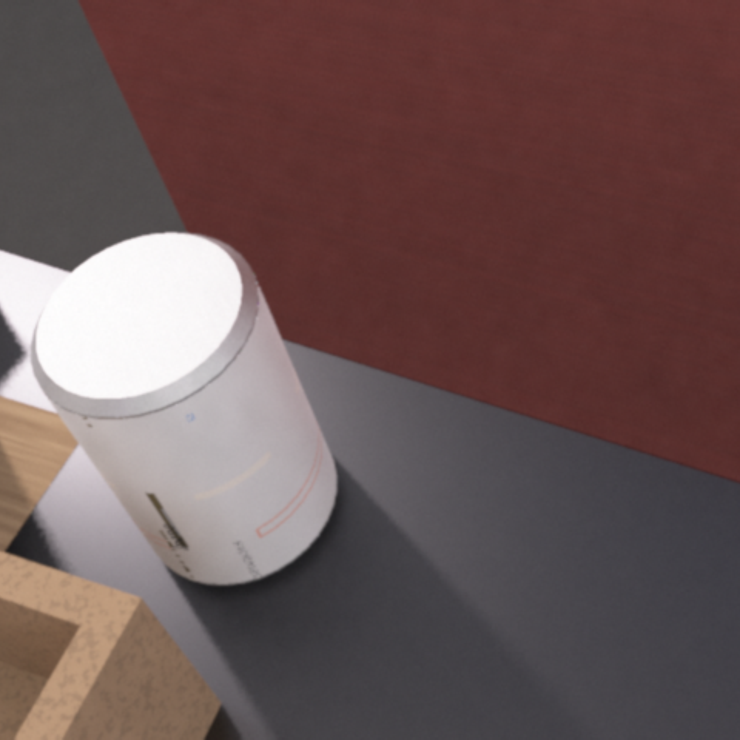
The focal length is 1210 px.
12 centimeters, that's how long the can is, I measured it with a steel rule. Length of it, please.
12 centimeters
